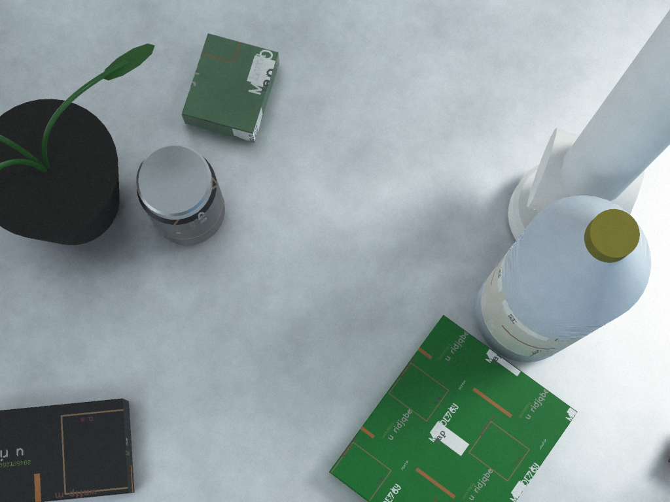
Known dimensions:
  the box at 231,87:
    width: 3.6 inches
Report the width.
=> 3.6 inches
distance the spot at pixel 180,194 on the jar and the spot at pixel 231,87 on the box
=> 7.6 inches
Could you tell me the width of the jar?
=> 3.2 inches
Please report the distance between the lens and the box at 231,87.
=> 52.6 inches
